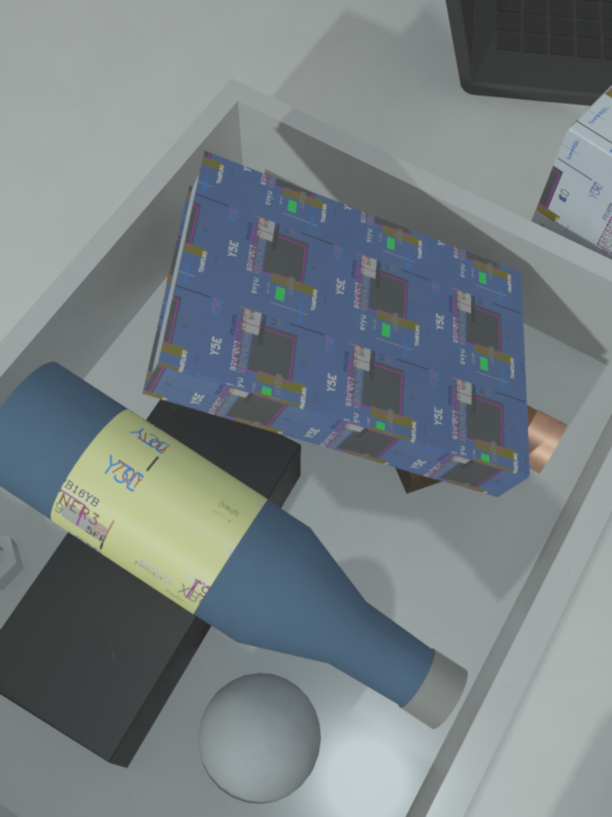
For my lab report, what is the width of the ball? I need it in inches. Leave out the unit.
2.2
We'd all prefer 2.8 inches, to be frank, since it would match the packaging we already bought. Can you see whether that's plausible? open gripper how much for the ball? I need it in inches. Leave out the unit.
2.2
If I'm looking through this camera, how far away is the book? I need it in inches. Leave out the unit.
16
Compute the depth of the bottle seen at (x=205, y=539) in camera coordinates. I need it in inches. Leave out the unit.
14.3
